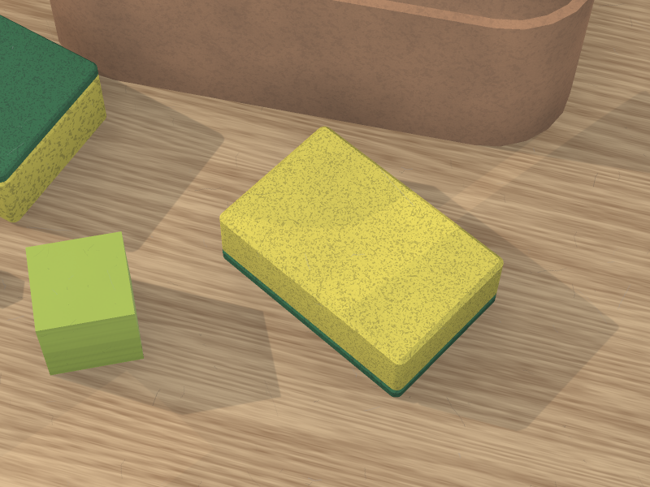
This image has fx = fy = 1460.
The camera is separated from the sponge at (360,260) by 24.3 inches.
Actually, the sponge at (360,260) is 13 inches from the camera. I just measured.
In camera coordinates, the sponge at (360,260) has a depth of 13 inches.
